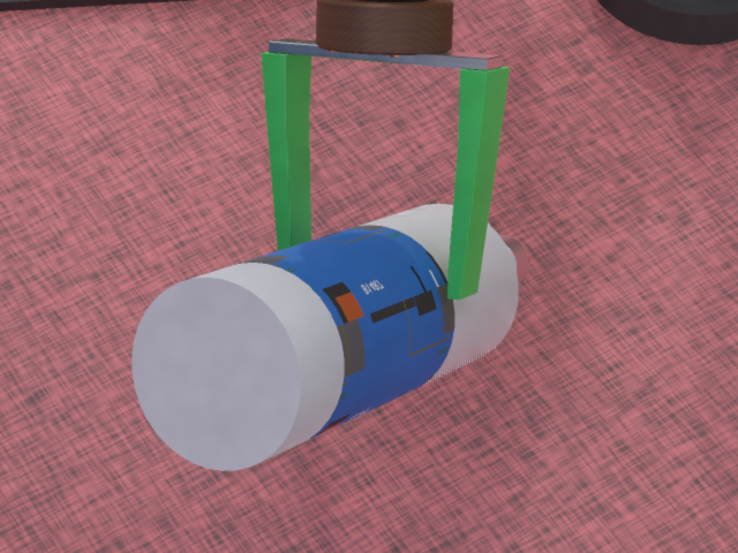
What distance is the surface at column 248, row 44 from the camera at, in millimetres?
That's 1416 millimetres.
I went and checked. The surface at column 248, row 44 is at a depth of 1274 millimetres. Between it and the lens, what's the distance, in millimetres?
1274 millimetres from the camera.
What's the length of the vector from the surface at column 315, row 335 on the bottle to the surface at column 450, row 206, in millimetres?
It comes to 191 millimetres.
